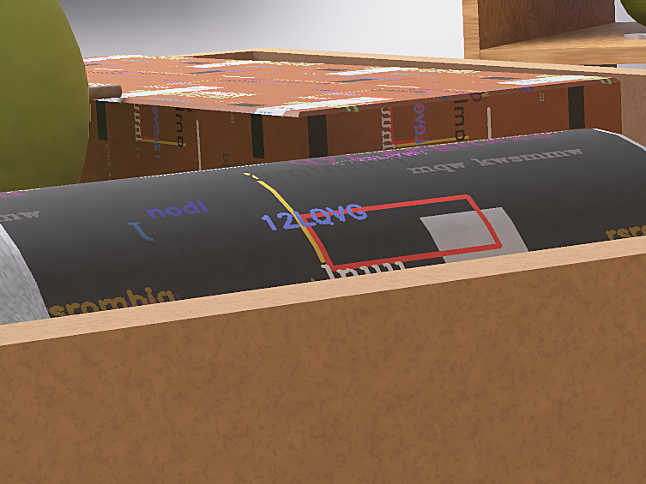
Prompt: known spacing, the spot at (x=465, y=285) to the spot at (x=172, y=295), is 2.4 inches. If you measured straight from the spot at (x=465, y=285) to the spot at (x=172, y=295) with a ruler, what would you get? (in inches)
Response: 2.4 inches

